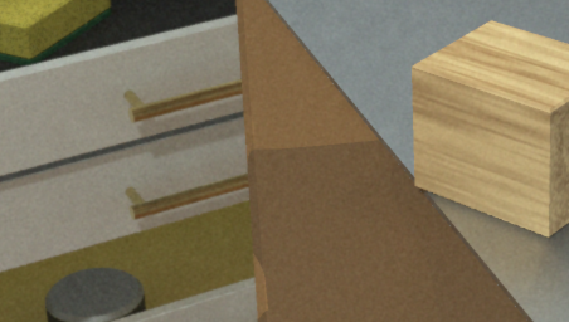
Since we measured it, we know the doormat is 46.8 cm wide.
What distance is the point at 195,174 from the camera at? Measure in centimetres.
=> 134.5 cm.
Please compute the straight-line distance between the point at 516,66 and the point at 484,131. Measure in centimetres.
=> 1.8 cm.
